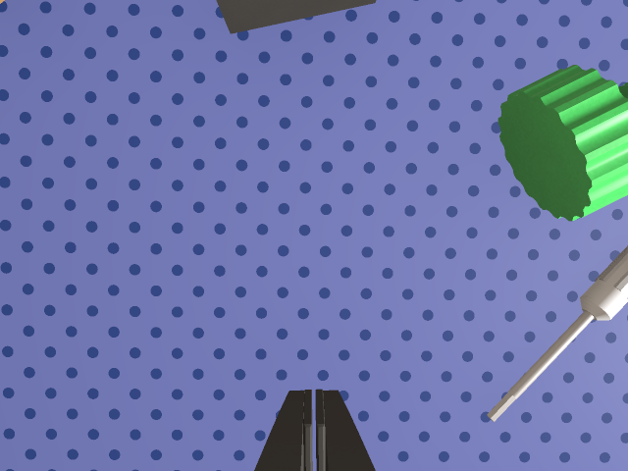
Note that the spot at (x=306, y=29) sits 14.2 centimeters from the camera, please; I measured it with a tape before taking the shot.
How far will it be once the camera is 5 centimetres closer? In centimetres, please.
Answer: Going by the figure you gave, it's 9.2 centimetres.
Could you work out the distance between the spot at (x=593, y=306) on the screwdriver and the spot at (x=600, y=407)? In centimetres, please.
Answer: Straight line: 3.7 centimetres.
